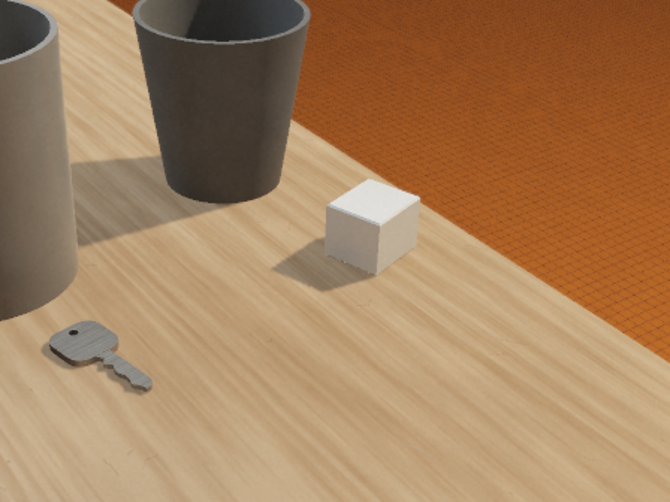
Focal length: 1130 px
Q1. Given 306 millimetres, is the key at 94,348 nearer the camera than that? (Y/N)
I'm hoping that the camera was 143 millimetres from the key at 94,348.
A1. N

